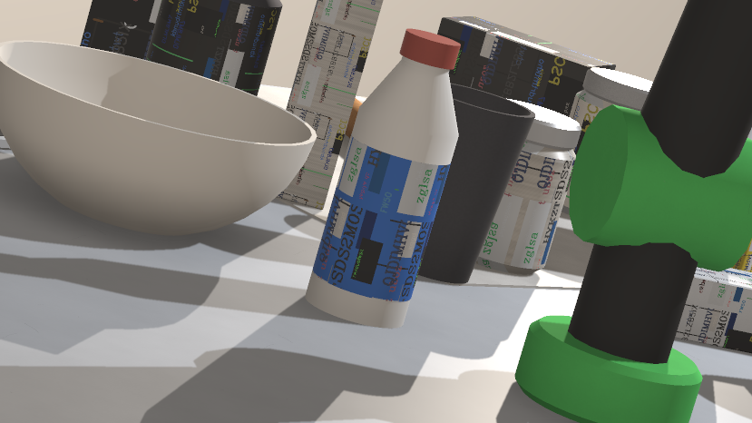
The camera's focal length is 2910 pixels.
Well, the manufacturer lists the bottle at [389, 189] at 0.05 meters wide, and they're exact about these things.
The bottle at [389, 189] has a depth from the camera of 1.39 meters.
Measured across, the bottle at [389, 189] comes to 0.05 meters.
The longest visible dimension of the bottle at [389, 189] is 0.14 meters.
